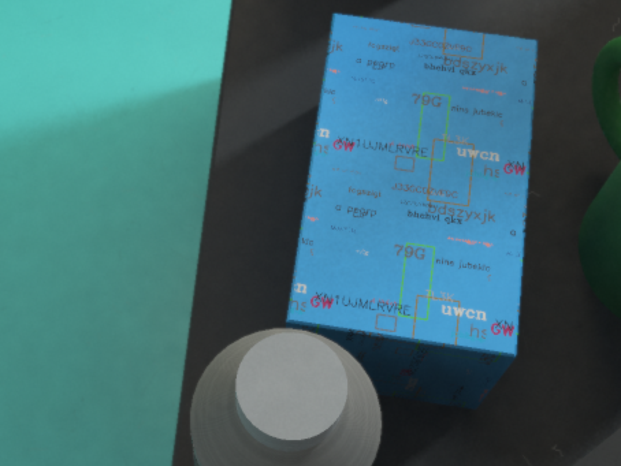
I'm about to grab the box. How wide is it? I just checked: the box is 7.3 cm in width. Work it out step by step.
True size = 7.3 cm, as given
No estimate is needed, so the answer is 7.3 cm.
